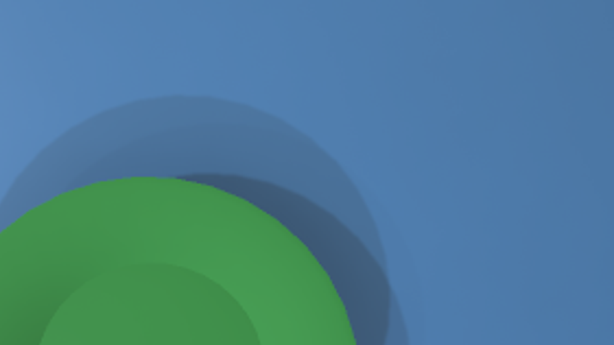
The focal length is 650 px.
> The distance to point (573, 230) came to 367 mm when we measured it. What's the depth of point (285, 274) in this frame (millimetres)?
331
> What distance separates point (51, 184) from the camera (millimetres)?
330
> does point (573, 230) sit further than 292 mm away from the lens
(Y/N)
Y.
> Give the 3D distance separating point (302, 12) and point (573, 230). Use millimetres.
187
